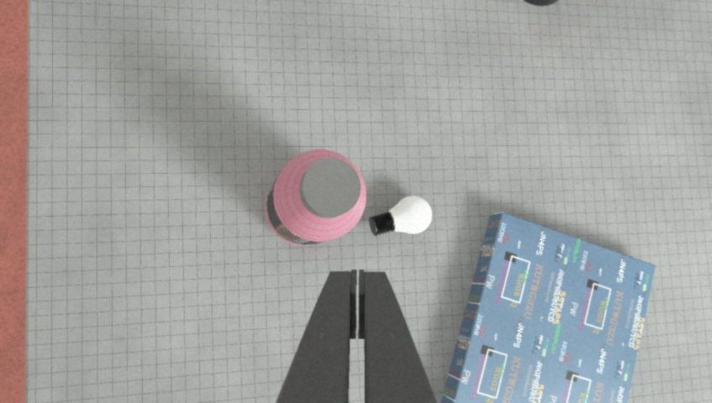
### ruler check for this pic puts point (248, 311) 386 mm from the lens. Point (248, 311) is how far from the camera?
386 mm

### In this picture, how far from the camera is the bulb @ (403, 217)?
393 mm

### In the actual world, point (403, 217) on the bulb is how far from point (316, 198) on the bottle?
110 mm

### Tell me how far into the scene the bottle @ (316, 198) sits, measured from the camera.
296 mm

